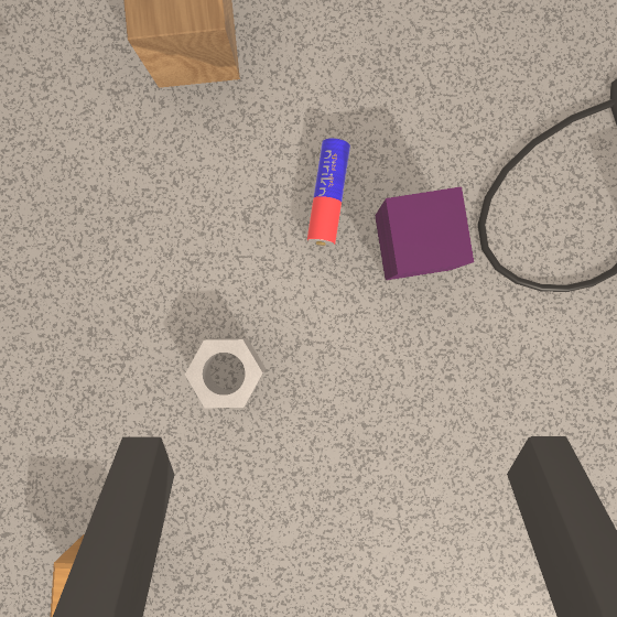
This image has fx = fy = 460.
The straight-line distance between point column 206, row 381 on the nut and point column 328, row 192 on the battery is 10.9 centimetres.
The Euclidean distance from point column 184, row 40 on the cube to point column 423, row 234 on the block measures 13.4 centimetres.
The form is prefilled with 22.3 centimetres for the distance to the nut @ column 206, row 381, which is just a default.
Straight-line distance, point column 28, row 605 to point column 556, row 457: 26.3 centimetres.
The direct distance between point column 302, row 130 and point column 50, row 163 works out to 13.1 centimetres.
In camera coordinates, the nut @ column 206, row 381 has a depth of 22.2 centimetres.
